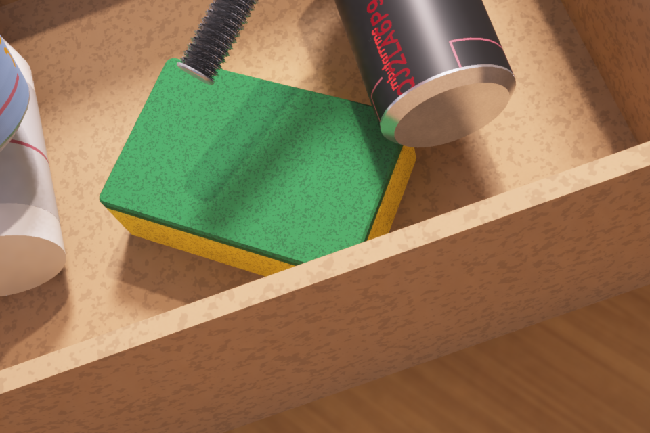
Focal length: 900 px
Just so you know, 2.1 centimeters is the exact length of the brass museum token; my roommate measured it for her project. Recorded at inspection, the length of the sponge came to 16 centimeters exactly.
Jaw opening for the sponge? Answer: 11 centimeters
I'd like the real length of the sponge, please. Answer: 16 centimeters
